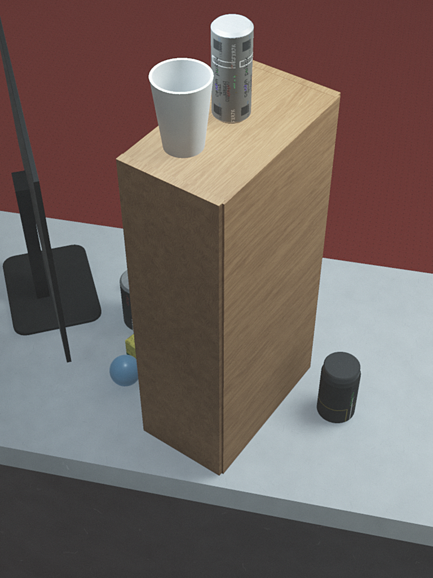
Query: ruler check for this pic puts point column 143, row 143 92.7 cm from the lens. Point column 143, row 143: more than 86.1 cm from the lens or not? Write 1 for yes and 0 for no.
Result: 1
